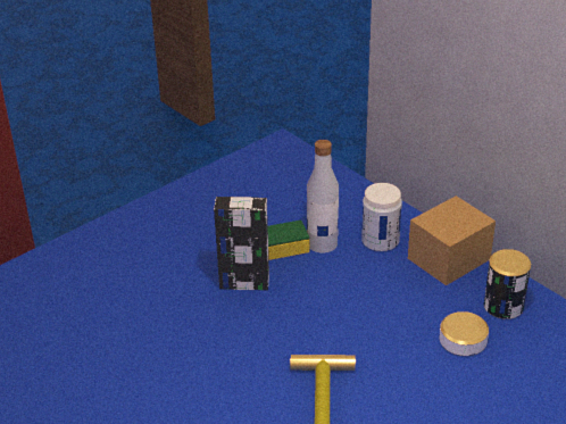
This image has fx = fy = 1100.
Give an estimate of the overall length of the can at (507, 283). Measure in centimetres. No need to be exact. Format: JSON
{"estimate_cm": 13}
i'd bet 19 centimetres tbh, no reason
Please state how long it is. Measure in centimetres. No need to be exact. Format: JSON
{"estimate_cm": 13}
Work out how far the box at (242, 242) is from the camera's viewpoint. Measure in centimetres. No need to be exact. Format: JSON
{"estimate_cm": 197}
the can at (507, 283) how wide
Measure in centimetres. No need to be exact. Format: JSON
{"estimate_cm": 7}
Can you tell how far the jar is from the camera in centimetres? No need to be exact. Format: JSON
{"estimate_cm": 208}
